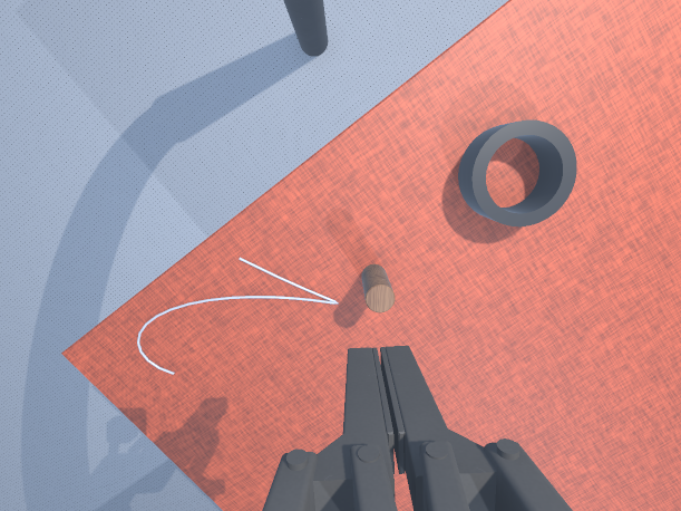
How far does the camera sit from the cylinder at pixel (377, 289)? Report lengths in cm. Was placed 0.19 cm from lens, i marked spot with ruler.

It looks closer to 38.1 cm, so I'd double-check that 0.19 cm.

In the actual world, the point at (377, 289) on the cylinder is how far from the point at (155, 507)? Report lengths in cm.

Approx. 185.7 cm.

